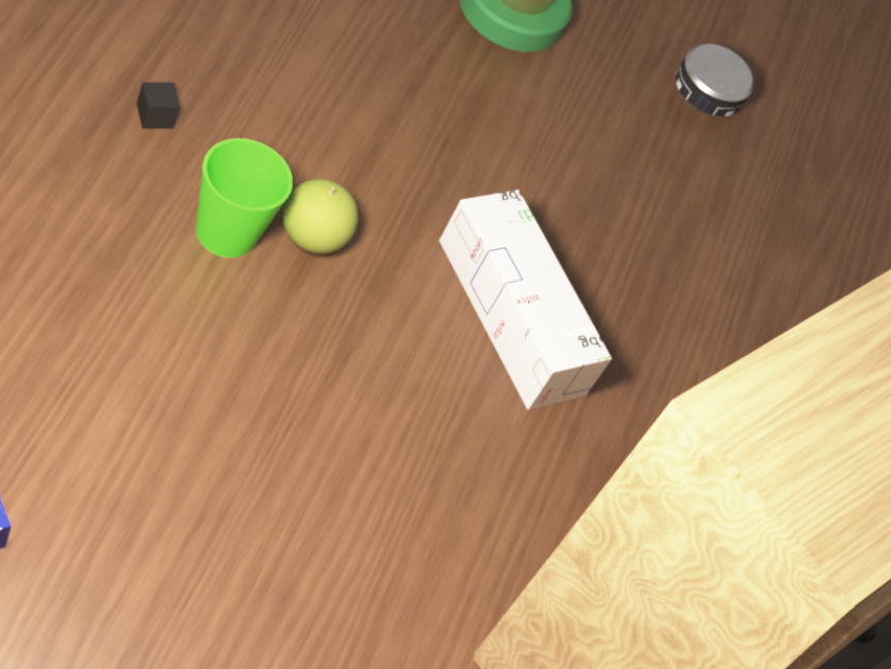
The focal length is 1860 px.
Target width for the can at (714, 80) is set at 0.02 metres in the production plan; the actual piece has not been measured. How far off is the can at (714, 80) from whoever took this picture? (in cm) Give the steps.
Actual span ≈ 8.3 cm
Opposite edges: (683, 61), (746, 100)
Span in the image = sqrt((746 - 683)^2 + (100 - 61)^2) = 74 px
Distance = focal length * actual span / span in the image = 1860 * 8.3 / 74 = 208.6 cm
